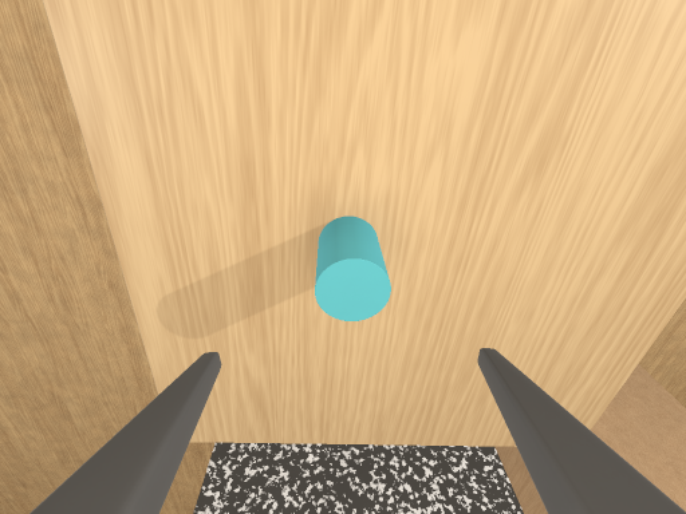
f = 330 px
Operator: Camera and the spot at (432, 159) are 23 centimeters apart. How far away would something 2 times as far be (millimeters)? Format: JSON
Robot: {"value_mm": 460}
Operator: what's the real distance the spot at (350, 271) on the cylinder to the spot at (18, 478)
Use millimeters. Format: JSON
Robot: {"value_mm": 2297}
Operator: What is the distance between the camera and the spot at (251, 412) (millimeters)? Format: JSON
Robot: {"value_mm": 357}
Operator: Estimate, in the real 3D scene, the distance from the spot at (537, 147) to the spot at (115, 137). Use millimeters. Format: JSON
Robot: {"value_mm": 285}
